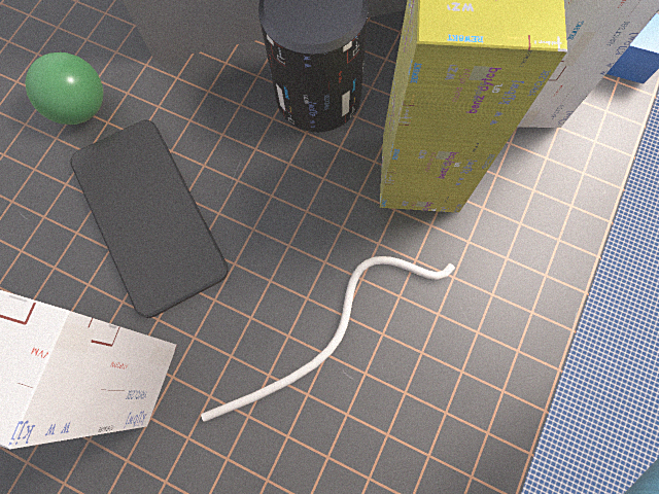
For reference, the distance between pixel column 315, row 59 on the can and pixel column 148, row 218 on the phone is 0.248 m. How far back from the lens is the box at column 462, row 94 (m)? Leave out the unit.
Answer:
0.342
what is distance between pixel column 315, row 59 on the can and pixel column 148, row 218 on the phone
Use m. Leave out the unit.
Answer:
0.248
